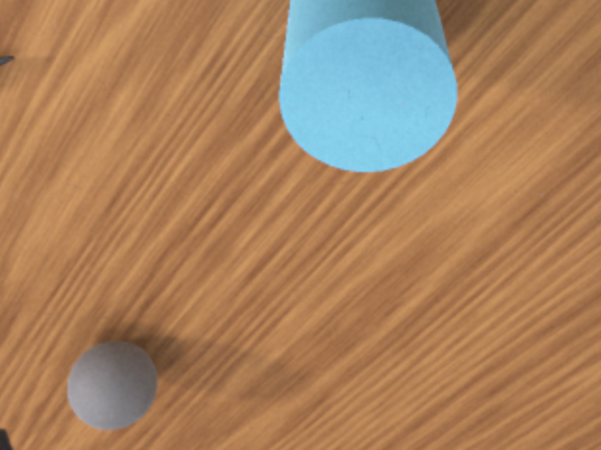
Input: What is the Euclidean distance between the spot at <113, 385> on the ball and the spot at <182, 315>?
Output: 1.8in
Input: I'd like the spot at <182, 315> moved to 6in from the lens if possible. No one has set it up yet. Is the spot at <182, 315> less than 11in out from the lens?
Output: nope
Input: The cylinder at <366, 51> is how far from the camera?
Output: 7.1in
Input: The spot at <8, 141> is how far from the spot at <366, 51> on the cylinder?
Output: 6.9in
